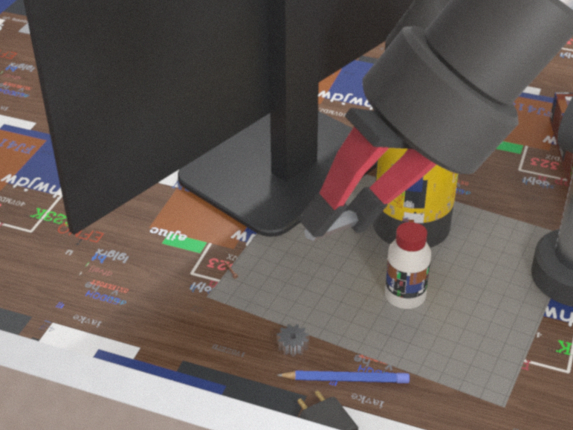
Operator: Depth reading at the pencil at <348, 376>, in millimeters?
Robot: About 944 millimetres
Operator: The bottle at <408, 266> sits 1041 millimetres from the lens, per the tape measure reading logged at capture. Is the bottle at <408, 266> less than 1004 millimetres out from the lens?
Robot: No
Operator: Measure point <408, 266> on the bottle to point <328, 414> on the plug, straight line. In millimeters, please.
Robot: About 186 millimetres
